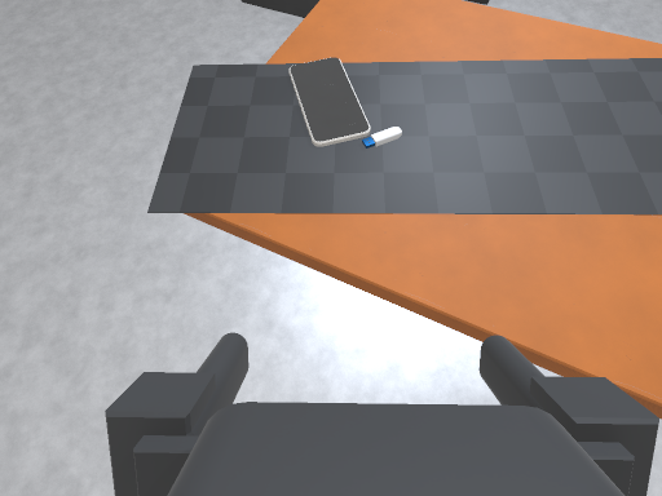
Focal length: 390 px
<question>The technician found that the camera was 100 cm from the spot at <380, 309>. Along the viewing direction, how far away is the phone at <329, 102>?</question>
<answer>Roughly 43.7 cm.</answer>
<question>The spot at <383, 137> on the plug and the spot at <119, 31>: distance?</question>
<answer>Roughly 175.1 cm.</answer>
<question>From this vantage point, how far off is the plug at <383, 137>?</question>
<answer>Roughly 40.6 cm.</answer>
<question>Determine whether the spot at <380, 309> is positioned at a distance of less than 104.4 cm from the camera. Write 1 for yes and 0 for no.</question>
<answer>1</answer>
